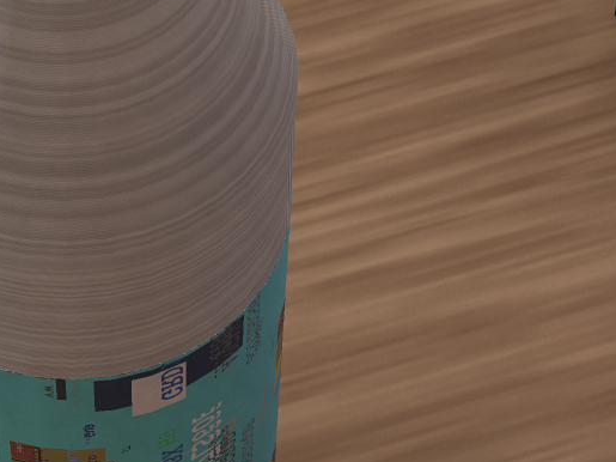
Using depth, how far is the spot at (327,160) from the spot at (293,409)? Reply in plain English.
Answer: Around 73 millimetres.
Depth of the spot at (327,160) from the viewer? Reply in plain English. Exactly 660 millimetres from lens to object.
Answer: You said it's 660 millimetres.
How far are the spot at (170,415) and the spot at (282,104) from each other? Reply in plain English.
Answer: I get 67 millimetres.
